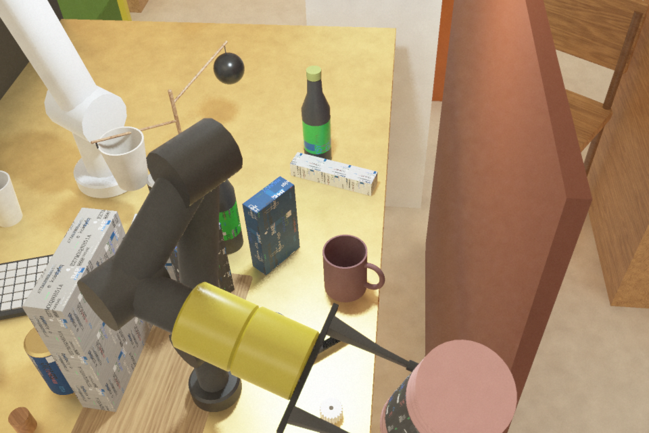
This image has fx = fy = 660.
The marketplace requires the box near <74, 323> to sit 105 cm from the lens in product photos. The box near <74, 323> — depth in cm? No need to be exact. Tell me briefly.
The depth of the box near <74, 323> is 88 cm.
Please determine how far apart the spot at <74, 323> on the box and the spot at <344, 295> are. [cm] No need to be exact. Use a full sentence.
A string stretched from the spot at <74, 323> on the box to the spot at <344, 295> would measure 47 cm.
